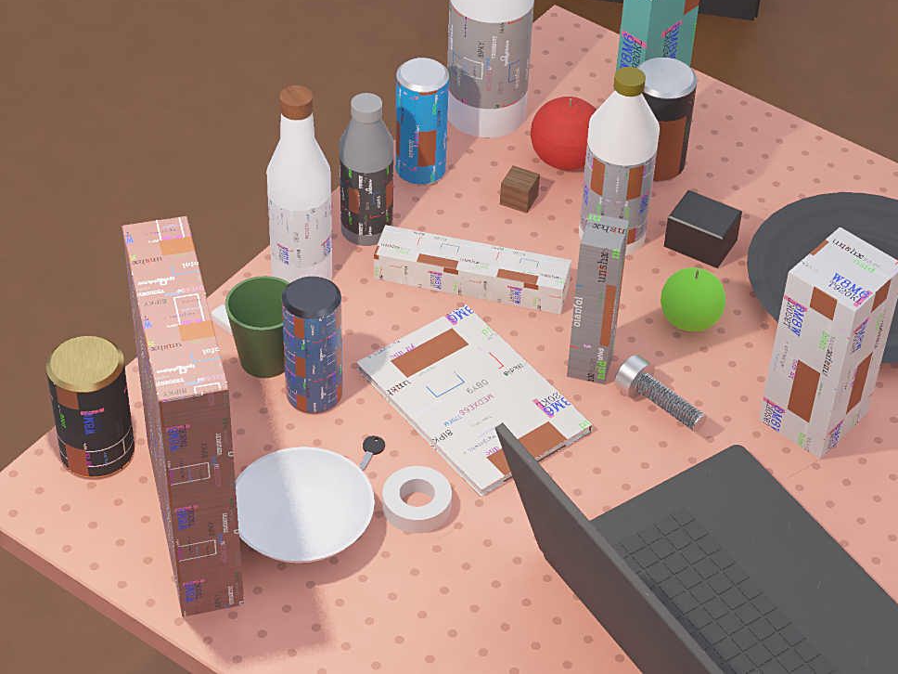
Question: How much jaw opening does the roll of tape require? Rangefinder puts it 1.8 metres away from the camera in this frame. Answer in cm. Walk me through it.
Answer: Distance from the camera = 180.0 cm (given)
Edges: (382, 499), (451, 499)
Size in pixels = 451 - 382 = 69 px
Focal length ≈ 2010 px
True size = distance from the camera × size in pixels / focal length = 180.0 × 69 / 2010 = 6.2 cm
